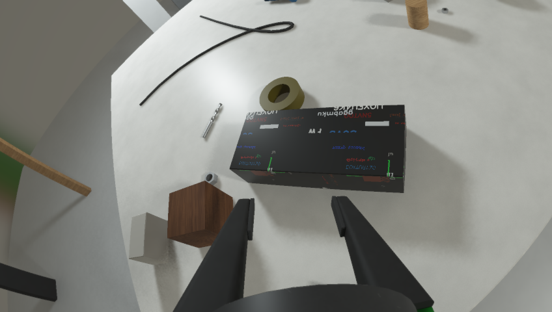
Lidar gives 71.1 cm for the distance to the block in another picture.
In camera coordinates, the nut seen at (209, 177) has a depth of 36.2 cm.
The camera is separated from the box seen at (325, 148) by 25.8 cm.
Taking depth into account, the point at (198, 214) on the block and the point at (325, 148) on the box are 14.5 cm apart.
